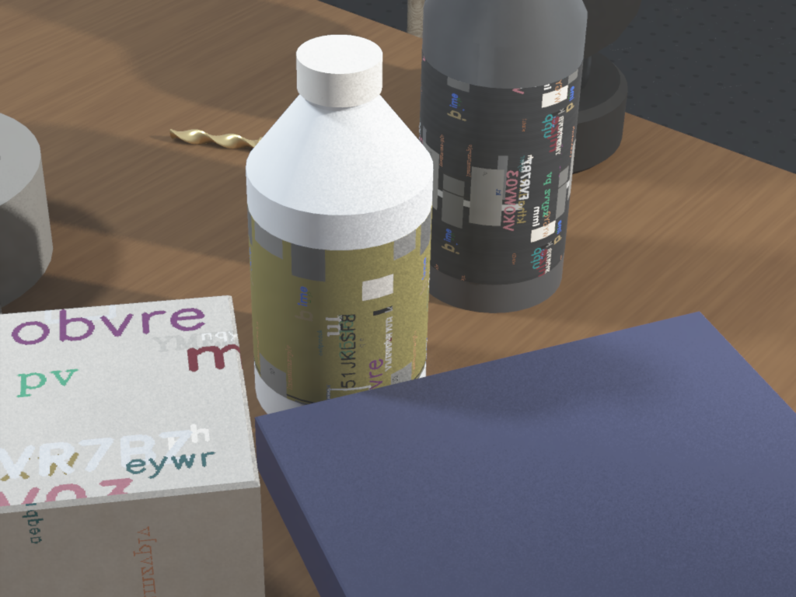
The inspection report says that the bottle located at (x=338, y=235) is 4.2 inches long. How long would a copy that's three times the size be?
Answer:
It works out to 12.6 inches.
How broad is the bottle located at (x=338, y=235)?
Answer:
2.1 inches wide.
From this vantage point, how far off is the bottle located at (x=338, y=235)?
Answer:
Depth: 17.1 inches.
